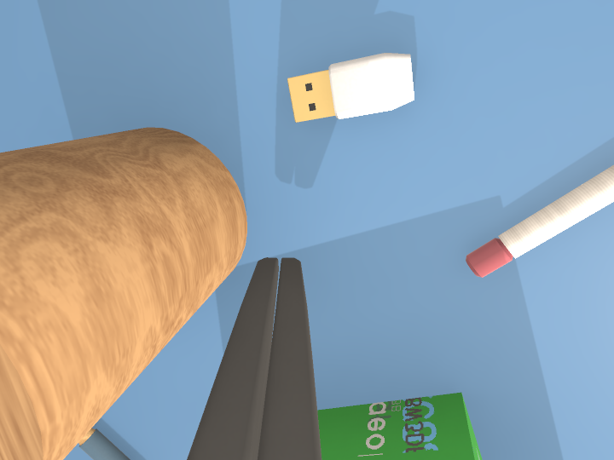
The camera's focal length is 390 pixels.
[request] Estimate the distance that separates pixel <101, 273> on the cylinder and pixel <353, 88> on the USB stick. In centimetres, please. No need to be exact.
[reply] 7
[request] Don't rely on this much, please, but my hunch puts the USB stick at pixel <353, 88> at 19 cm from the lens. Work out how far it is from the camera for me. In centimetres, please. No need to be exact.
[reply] 10
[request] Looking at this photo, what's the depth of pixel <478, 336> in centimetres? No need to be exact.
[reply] 13
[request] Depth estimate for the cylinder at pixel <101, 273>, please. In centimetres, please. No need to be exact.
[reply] 7
